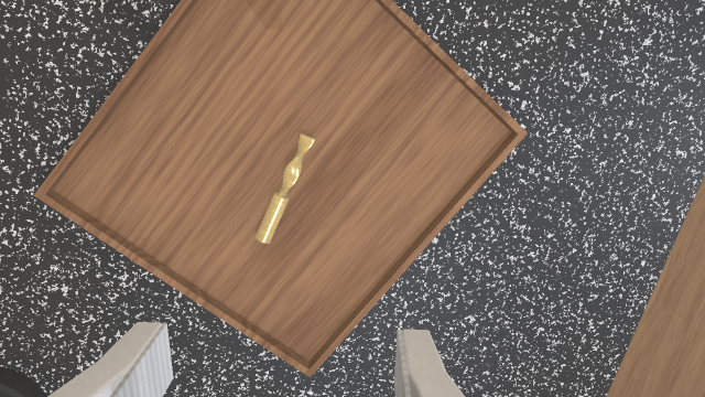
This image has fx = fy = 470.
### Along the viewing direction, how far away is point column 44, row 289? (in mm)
354 millimetres

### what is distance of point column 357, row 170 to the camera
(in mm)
359 millimetres

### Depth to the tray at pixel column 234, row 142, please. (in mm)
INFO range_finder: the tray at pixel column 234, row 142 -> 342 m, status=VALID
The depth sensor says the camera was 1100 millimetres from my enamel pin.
I think there's been a mix-up: it looks like 342 millimetres, not 342 m.

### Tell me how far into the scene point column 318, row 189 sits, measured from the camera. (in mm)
359 millimetres

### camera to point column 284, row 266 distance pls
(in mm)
371 millimetres

